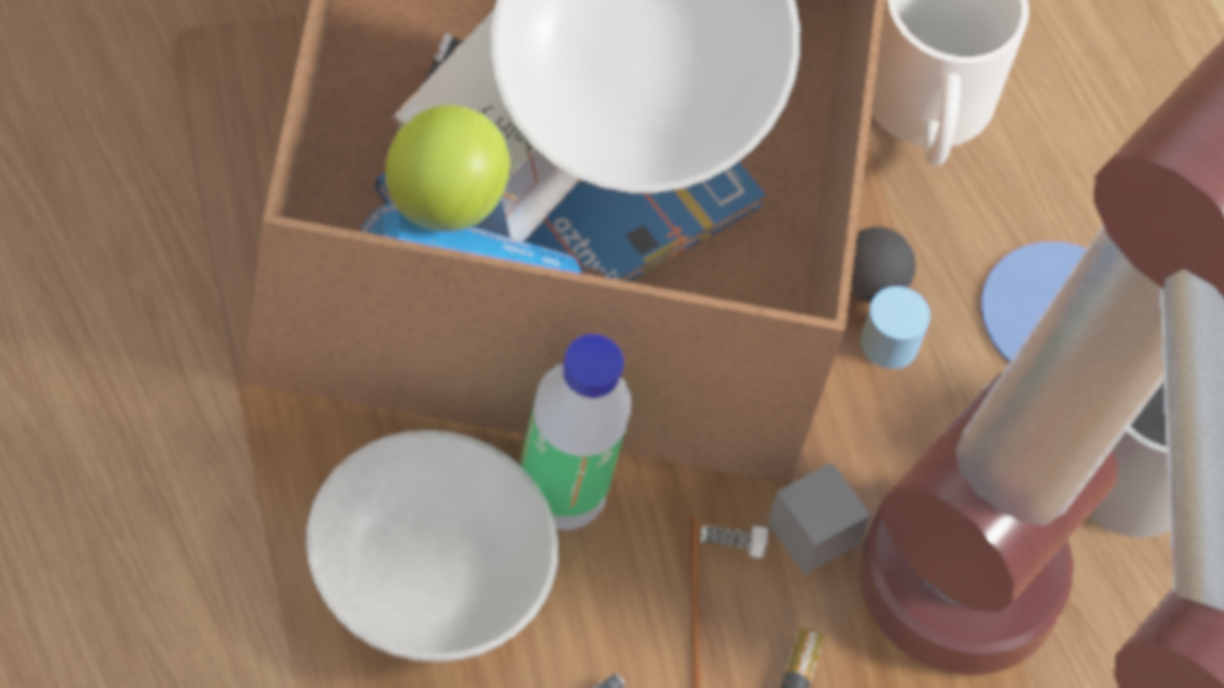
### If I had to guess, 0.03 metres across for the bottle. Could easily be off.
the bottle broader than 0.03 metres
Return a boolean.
True

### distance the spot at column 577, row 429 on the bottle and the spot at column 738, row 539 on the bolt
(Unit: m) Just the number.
0.14

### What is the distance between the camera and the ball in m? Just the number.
2.36

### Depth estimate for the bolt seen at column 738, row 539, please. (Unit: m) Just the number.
2.28

